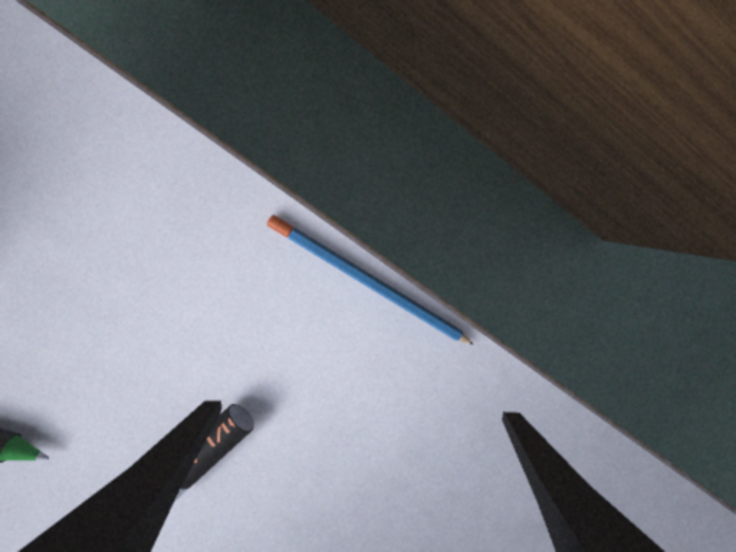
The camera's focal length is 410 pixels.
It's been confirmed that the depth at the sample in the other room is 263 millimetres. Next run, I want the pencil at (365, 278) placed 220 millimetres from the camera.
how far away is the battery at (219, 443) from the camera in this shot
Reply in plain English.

The range from the camera to the battery at (219, 443) is 242 millimetres.

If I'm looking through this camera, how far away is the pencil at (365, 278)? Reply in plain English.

The depth at the pencil at (365, 278) is 244 millimetres.

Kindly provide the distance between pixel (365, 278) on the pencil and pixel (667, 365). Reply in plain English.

The 3D distance between pixel (365, 278) on the pencil and pixel (667, 365) comes to 1126 millimetres.

